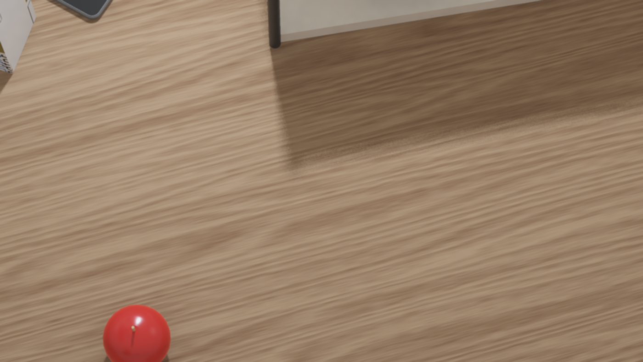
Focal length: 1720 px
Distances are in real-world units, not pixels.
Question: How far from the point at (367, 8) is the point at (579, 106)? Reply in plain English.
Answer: It's about 0.24 metres.

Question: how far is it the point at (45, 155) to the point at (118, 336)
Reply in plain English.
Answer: About 0.23 metres.

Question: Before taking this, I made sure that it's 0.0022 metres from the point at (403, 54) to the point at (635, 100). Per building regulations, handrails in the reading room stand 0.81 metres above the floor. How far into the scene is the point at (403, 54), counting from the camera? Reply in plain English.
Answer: Looks like 1.76 metres.

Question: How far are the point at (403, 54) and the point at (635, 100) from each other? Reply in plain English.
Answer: About 0.24 metres, going by the photo. Is 0.0022 metres a typo?

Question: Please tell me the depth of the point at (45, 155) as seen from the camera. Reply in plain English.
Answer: I'd estimate 1.71 metres.

